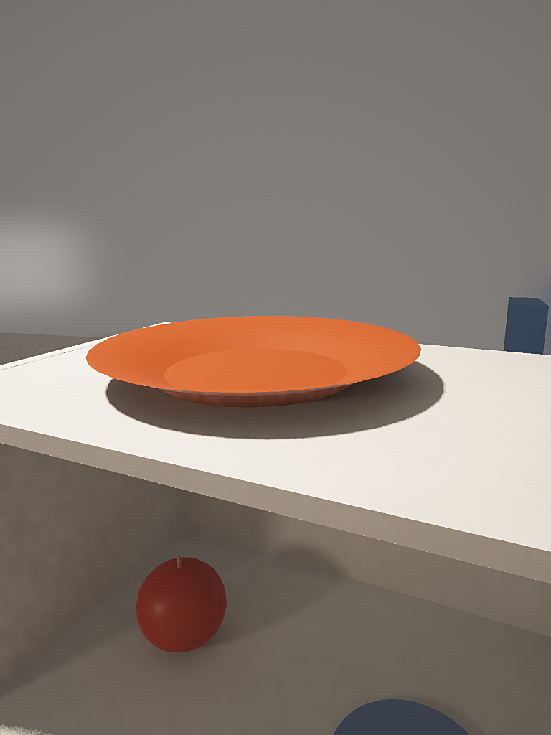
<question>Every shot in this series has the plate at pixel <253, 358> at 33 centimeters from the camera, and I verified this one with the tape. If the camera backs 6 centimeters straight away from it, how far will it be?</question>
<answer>39 centimeters</answer>
